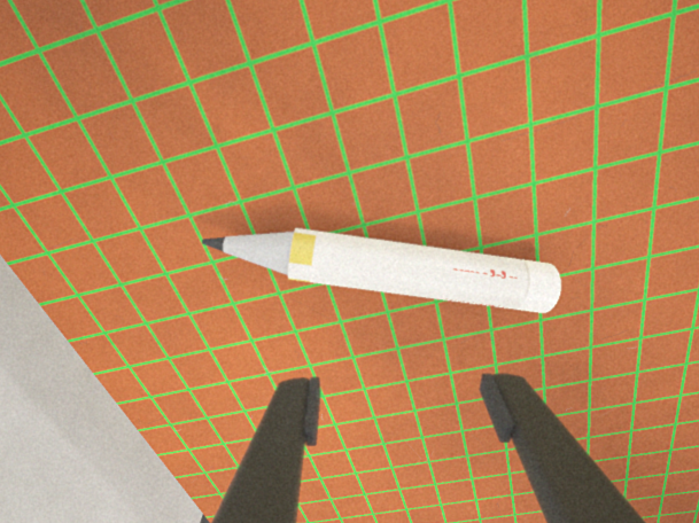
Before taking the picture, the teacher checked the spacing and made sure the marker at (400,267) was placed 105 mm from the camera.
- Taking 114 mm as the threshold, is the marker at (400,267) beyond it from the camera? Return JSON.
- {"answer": false}
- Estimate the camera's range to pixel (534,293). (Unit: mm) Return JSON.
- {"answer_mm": 107}
